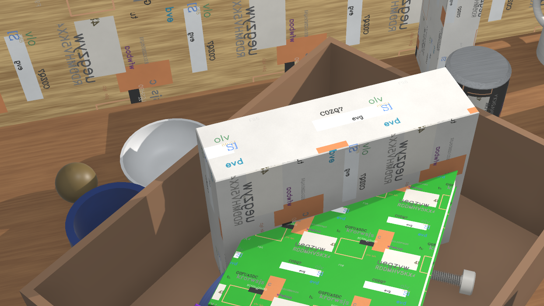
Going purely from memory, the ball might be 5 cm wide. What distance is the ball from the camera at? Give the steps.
Actual size ≈ 4.1 cm
Edge pixels: (57, 192), (91, 168)
Size in pixels = √((91 − 57)² + (192 − 168)²) = 42 px
Focal length ≈ 760 px
Distance from the camera = focal length × actual size ÷ size in pixels = 760 × 4.1 ÷ 42 = 74.2 cm
